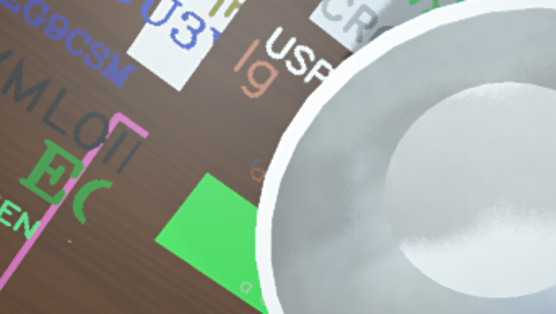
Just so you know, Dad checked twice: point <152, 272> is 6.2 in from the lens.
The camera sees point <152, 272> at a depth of 6.2 in.
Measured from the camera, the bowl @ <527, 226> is 5.4 in away.
